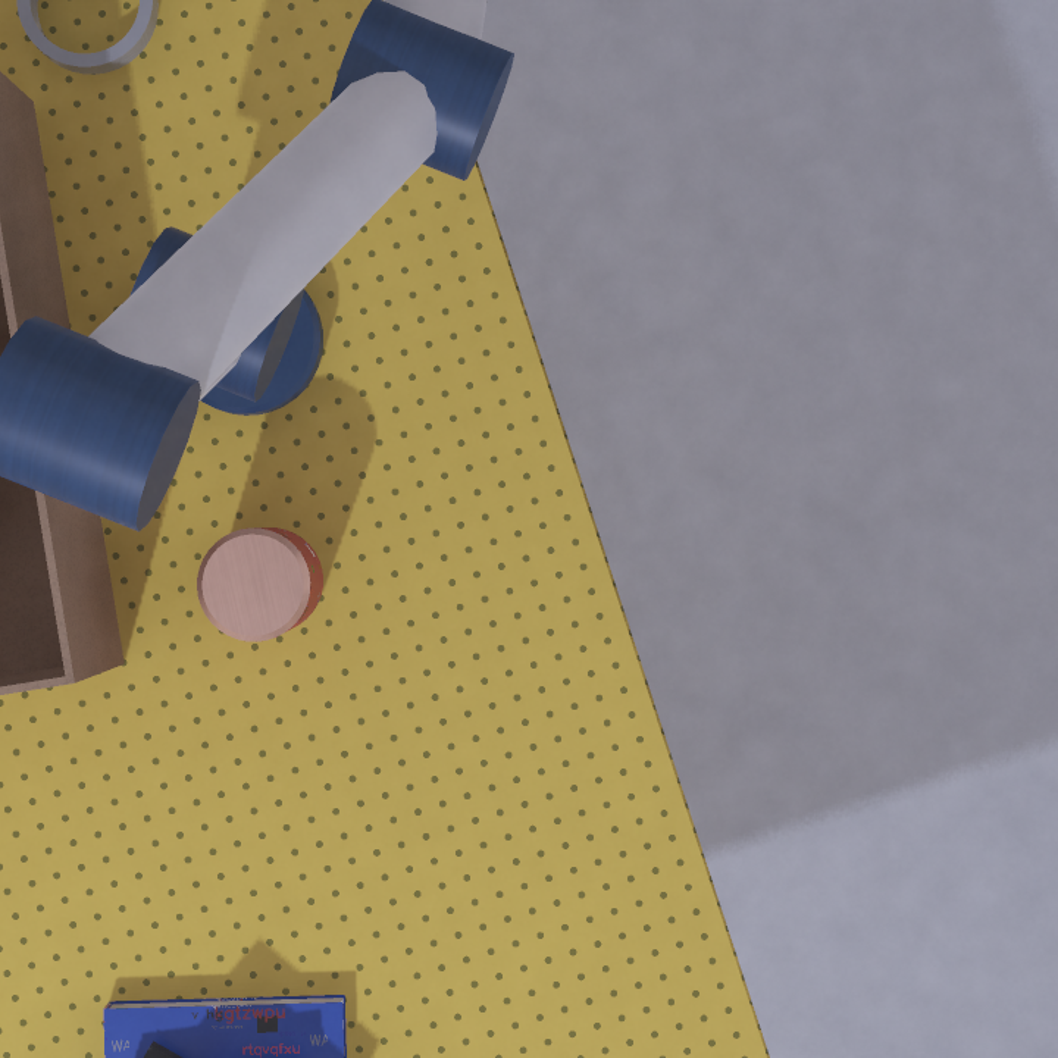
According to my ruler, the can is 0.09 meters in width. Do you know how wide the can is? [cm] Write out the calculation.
True size ≈ 9.0 cm, as given
So the width is 9.0 cm.
